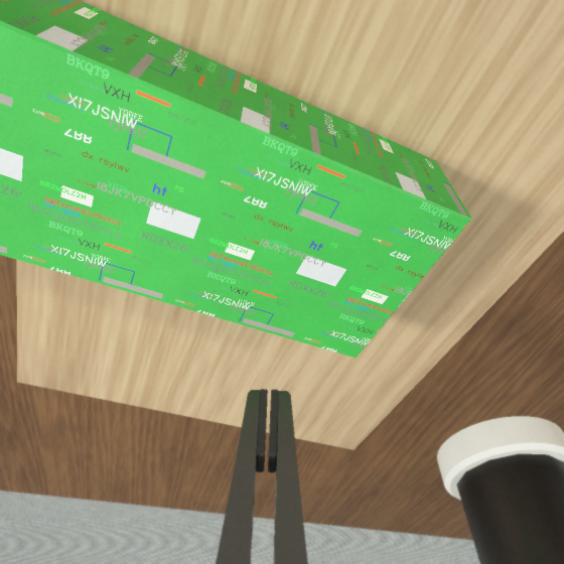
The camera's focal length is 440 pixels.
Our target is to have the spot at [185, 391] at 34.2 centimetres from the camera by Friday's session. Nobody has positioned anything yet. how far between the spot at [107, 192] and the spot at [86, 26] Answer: 4.6 centimetres
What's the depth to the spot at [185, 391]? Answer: 27.3 centimetres
